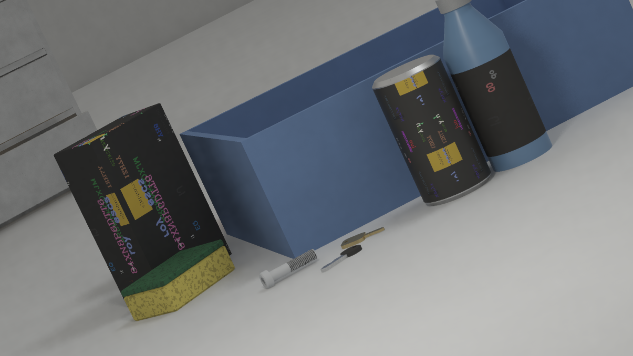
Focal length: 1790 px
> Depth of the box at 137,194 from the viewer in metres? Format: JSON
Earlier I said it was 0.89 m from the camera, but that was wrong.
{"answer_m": 1.74}
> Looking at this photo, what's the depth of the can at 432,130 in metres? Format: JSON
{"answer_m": 1.57}
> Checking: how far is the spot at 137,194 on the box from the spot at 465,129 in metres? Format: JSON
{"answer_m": 0.35}
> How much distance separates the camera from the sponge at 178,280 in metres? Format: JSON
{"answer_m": 1.67}
